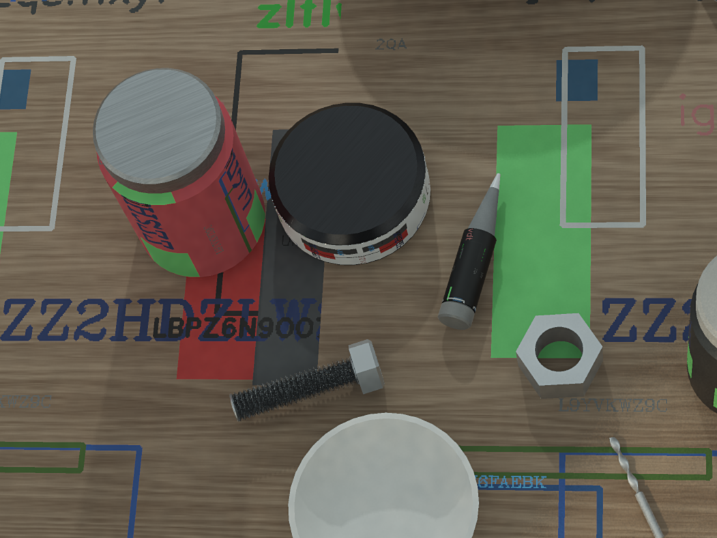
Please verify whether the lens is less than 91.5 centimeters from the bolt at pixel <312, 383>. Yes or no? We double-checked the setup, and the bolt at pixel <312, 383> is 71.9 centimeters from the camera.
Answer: Yes.
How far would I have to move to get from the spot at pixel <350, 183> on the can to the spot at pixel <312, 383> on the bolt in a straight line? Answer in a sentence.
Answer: The Euclidean distance from the spot at pixel <350, 183> on the can to the spot at pixel <312, 383> on the bolt measures 7.8 centimeters.
